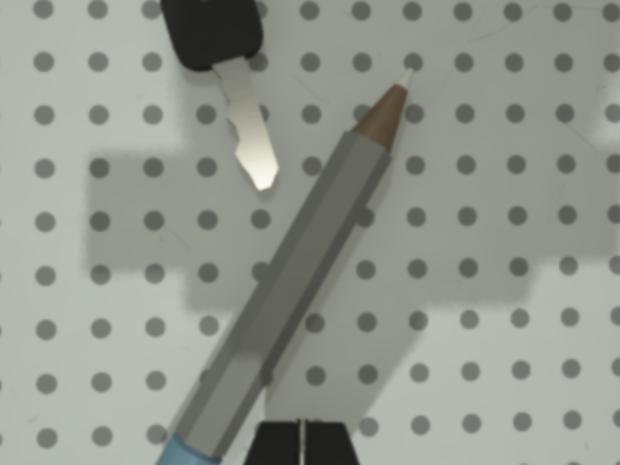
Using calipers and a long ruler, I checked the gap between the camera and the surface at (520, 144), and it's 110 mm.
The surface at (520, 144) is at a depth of 110 mm.
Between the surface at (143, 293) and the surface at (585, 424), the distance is 79 mm.
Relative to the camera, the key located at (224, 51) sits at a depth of 104 mm.
